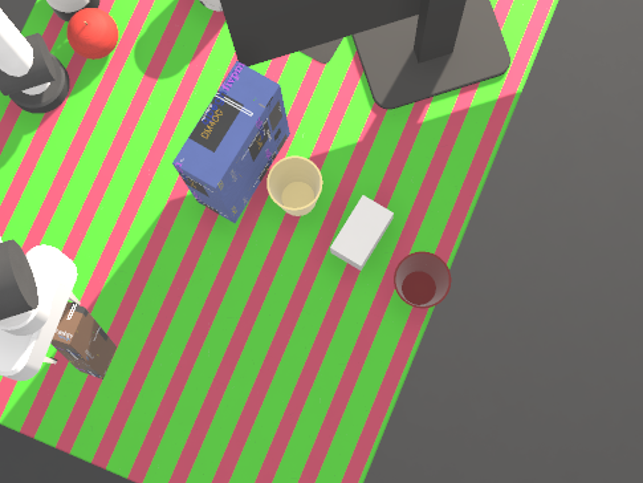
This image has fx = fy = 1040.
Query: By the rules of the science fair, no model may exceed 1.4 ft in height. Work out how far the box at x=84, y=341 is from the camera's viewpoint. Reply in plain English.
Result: 4.2 ft, roughly.
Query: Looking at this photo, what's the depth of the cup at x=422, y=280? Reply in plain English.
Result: It's roughly 5 ft from the lens.
